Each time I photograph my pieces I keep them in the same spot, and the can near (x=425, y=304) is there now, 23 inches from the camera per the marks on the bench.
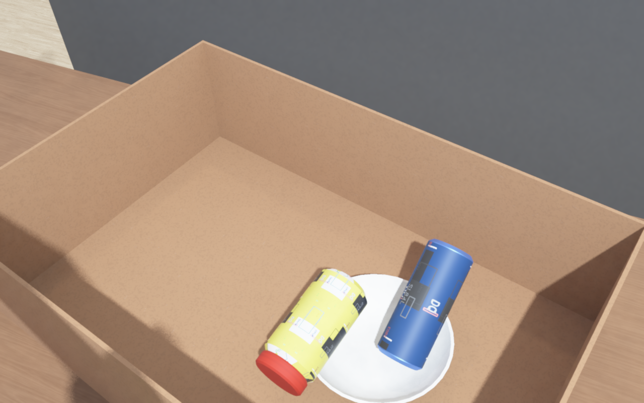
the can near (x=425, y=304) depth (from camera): 23 inches
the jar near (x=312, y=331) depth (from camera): 21.6 inches
